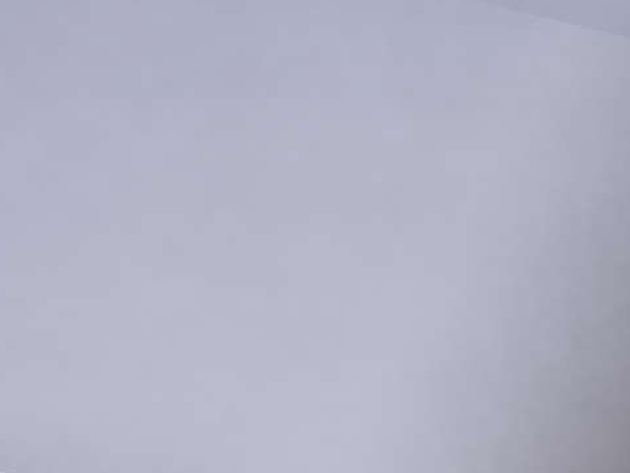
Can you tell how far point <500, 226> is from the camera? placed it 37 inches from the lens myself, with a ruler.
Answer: That's 37 inches.
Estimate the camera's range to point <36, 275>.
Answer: Depth: 36.1 inches.
